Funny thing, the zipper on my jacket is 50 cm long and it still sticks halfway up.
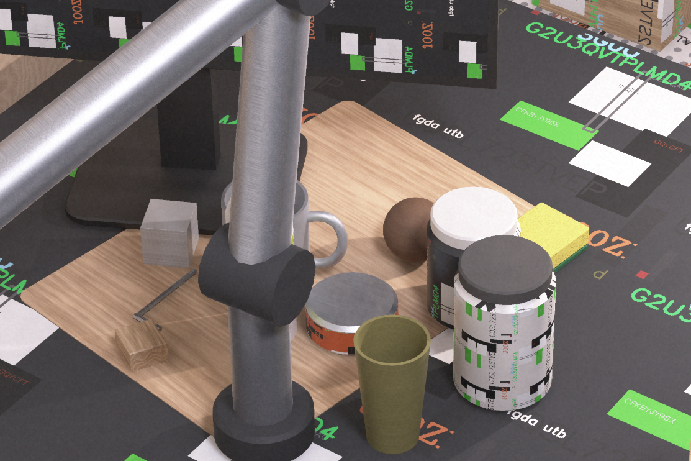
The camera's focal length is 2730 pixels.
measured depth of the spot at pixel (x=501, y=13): 292 cm.
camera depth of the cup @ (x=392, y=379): 233 cm.
